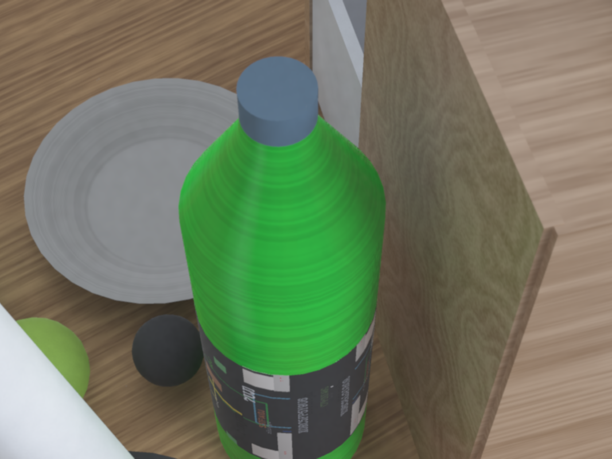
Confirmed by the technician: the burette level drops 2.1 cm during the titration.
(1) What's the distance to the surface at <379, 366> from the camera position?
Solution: Approximately 70.8 cm
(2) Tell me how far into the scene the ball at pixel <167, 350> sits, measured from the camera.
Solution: Approximately 66.9 cm
